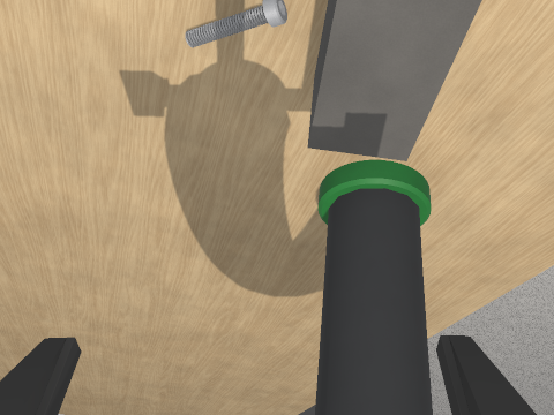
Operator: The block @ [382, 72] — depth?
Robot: 9.5 inches.
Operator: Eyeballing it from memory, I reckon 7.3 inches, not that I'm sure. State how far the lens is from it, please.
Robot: 9.5 inches.
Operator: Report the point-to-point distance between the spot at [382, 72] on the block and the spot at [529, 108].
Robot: 5.6 inches.
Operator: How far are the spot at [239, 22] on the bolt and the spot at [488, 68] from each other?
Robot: 5.9 inches.
